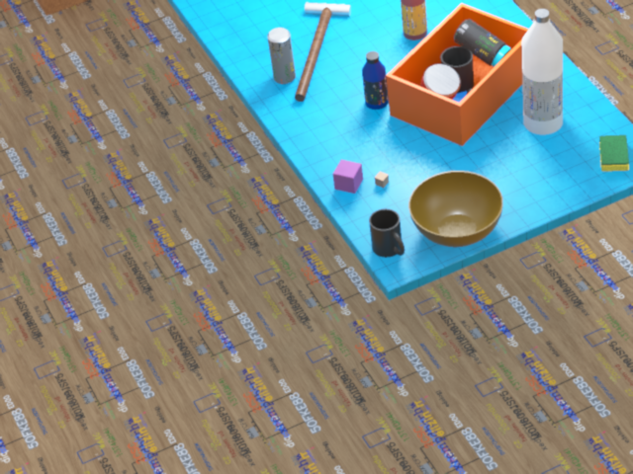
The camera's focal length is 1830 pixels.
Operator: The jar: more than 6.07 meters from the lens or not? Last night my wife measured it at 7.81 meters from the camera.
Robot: yes
